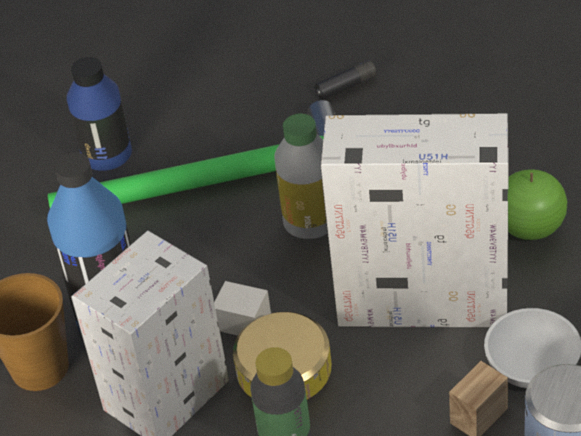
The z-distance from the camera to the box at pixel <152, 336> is 4 ft.
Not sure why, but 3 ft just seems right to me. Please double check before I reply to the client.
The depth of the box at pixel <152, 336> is 4 ft.
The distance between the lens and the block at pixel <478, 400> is 4 ft.
